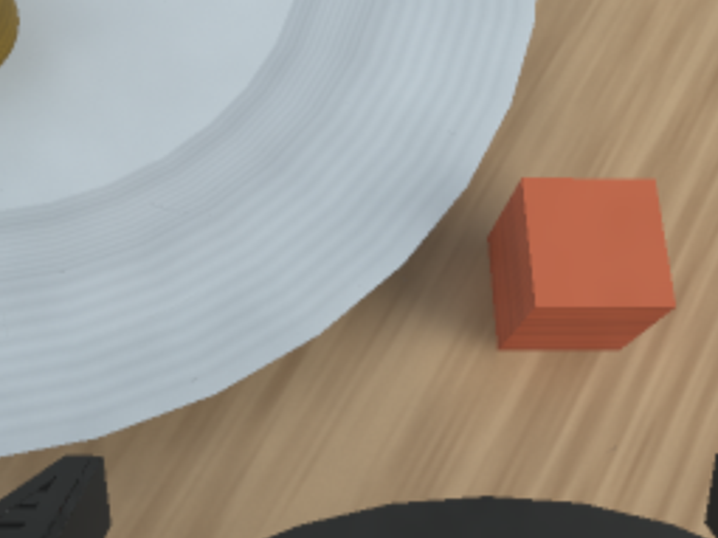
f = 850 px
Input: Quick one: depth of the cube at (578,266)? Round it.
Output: 16 centimeters.
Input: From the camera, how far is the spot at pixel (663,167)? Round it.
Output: 20 centimeters.
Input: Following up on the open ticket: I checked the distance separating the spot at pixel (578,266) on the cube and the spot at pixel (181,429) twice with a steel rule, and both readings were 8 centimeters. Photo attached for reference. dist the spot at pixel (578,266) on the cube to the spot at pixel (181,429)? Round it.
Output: 8 centimeters.
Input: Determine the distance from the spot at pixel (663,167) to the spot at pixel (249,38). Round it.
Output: 10 centimeters.
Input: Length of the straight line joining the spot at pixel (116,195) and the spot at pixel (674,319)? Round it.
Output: 12 centimeters.
